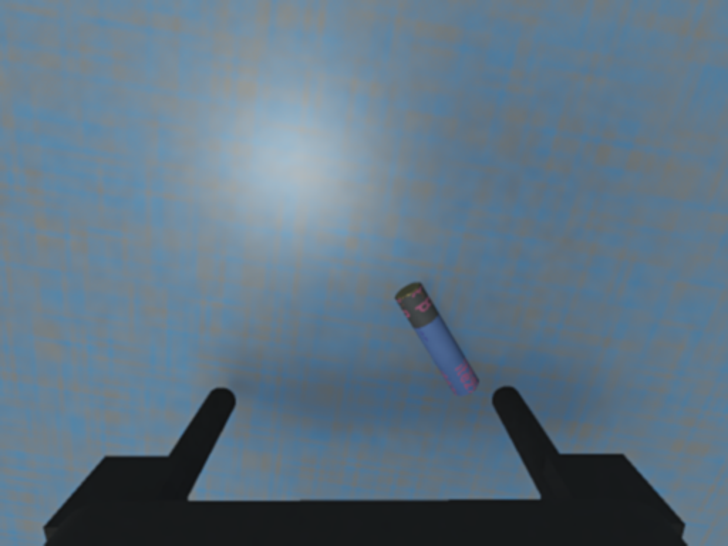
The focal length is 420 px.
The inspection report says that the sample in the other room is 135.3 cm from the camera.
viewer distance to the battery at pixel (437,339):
14.2 cm
